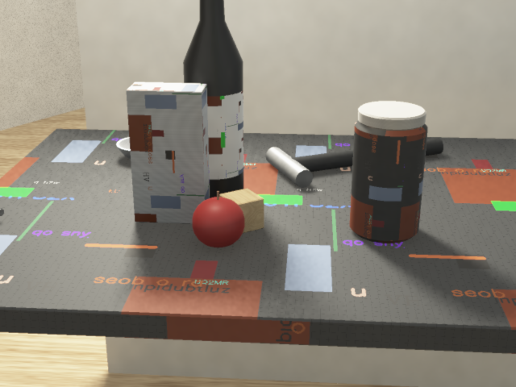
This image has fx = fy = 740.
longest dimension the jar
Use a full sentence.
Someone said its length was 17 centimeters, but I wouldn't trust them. The longest visible dimension of the jar is 16.6 centimeters.
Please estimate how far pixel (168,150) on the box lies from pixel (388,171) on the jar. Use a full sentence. The vector from pixel (168,150) on the box to pixel (388,171) on the jar has a length of 26.3 centimeters.
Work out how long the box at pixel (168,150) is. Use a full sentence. The span of the box at pixel (168,150) along its longest direction is 17.3 centimeters.
